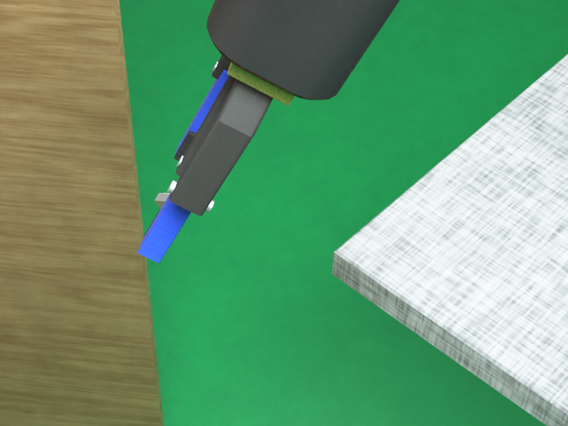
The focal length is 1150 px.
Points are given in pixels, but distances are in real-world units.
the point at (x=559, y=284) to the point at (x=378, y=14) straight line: 55.3 cm
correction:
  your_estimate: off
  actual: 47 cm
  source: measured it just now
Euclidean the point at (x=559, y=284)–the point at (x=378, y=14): 47 cm
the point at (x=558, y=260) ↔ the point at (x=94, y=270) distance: 40.5 cm
